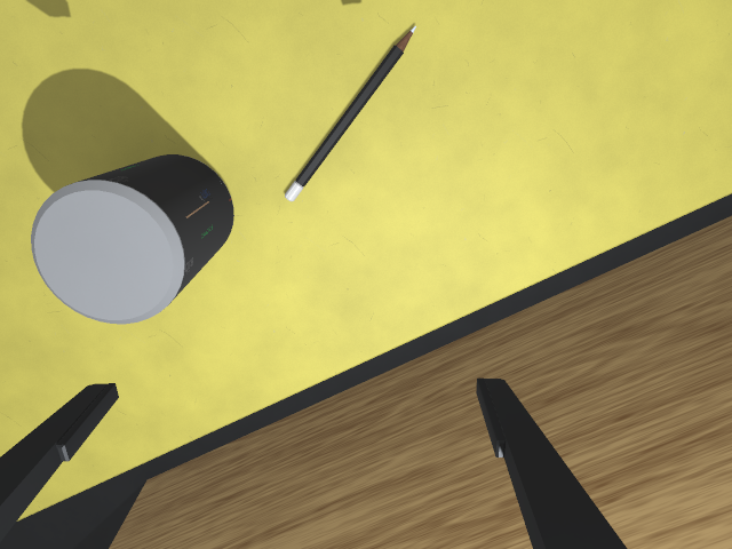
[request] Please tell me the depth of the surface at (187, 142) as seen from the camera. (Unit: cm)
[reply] The camera is 33 cm from the surface at (187, 142).
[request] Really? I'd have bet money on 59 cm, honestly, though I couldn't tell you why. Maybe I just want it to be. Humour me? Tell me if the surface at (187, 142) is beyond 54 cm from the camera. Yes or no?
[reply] no
